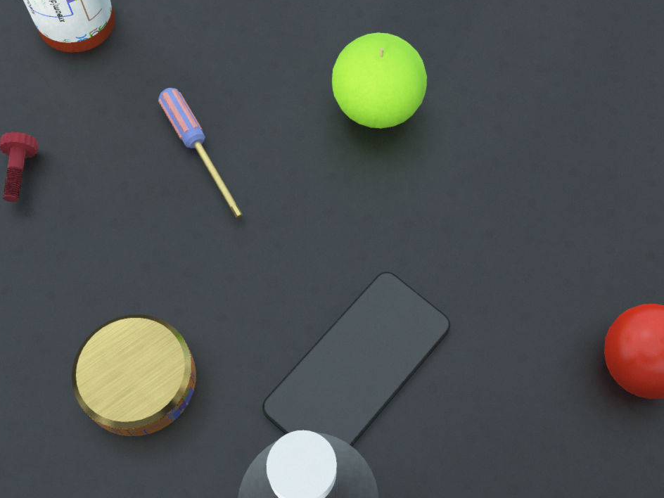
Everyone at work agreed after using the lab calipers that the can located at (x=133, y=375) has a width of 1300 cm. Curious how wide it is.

1300 cm can't be right. It looks like about 8.4 cm.

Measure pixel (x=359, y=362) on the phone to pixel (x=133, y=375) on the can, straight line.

It comes to 16.6 cm.

